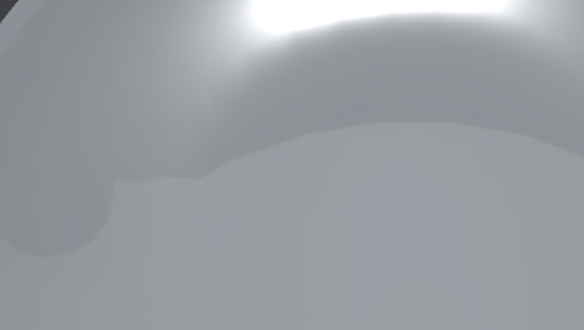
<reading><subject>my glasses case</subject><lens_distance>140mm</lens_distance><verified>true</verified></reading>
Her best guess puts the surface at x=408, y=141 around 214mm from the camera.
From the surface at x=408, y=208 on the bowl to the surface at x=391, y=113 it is 19mm.
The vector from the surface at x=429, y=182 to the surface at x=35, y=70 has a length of 74mm.
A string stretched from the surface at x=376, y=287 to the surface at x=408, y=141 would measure 30mm.
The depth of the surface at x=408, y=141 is 188mm.
